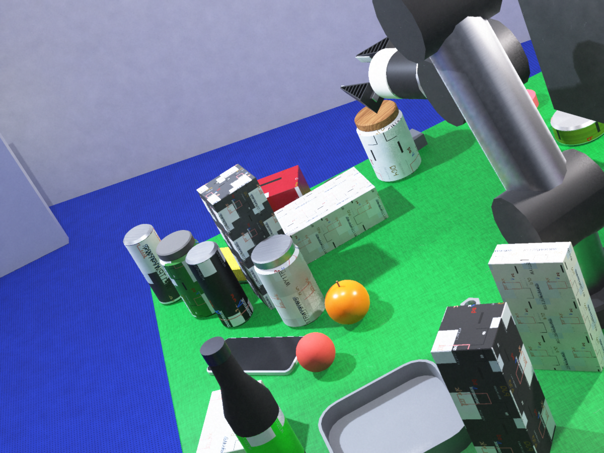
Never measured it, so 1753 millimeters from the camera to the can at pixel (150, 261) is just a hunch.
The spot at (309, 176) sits 3900 millimeters from the camera.
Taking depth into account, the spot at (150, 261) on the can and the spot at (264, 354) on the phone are 290 millimeters apart.
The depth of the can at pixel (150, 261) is 1692 millimeters.
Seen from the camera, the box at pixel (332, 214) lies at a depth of 1649 millimeters.
